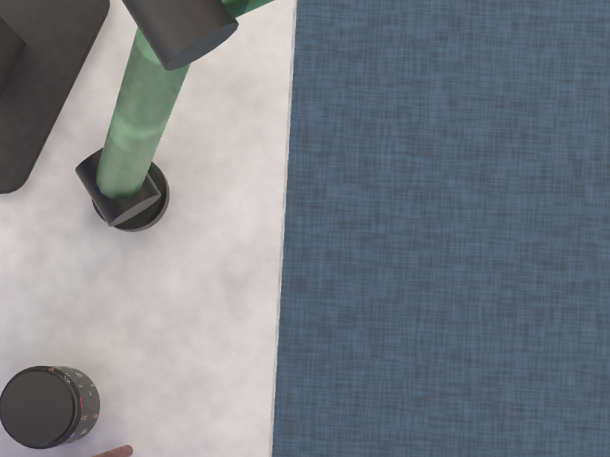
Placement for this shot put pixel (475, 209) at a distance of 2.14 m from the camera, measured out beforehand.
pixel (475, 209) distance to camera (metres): 2.14
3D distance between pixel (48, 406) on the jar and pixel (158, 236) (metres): 0.2
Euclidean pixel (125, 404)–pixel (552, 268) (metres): 0.8
